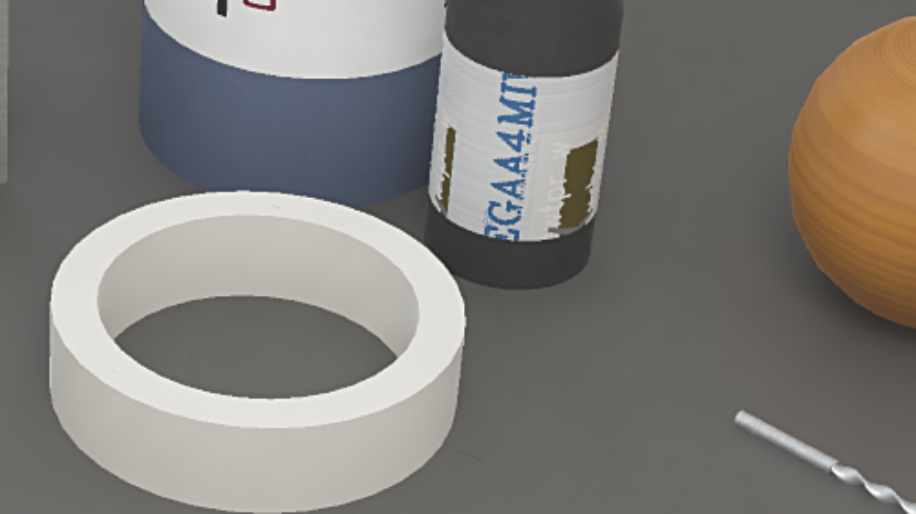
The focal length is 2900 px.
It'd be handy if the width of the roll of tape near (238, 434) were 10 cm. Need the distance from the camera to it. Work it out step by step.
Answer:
Physical size ≈ 9.5 cm
Edge pixels: (49, 341), (460, 363)
Apparent size = √((460 - 49)² + (363 - 341)²) = 412 px
Depth = focal length · physical size / apparent size = 2900 · 9.5 / 412 = 66.9 cm
